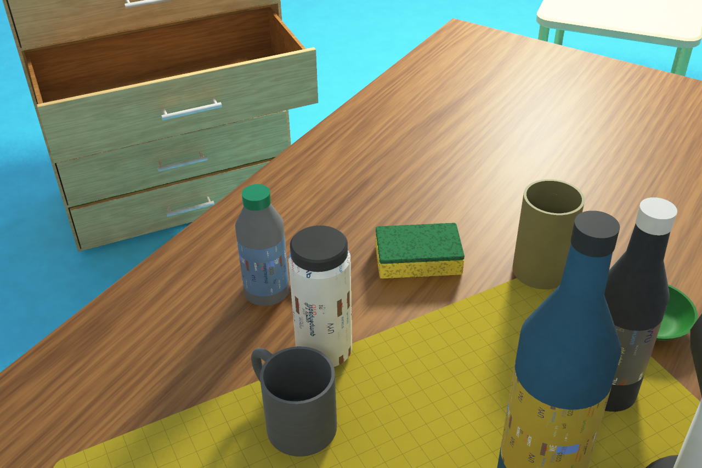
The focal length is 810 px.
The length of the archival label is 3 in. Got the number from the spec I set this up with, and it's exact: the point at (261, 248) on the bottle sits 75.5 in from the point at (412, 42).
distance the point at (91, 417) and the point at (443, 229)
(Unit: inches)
14
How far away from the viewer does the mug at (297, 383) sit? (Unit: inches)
24.8
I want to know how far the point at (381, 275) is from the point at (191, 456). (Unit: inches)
9.6
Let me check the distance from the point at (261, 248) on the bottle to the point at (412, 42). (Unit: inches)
75.5
